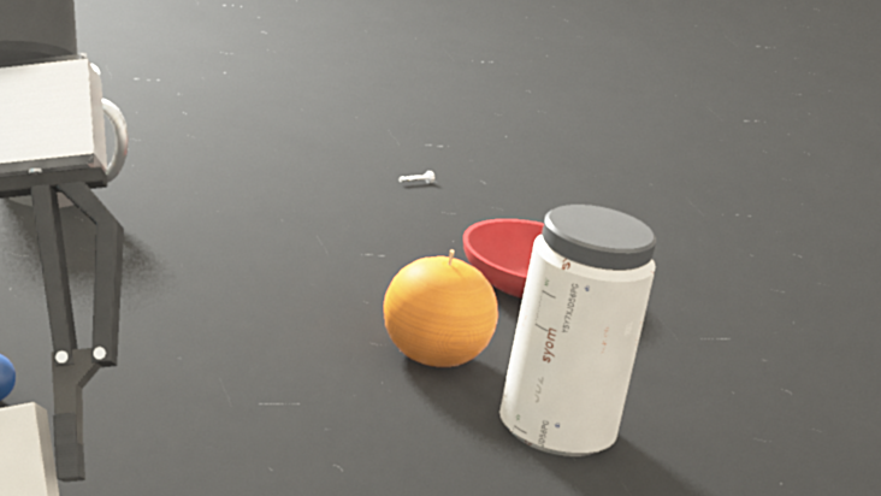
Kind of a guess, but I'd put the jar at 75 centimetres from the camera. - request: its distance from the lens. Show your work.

Real span: about 15.9 cm
Endpoints: (554, 453), (604, 208)
Span in pixels = sqrt((604 - 554)^2 + (453 - 208)^2) = 250 px
Focal length: about 2100 px
Distance from the camera = focal length * real span / span in pixels = 2100 * 15.9 / 250 = 133.6 cm
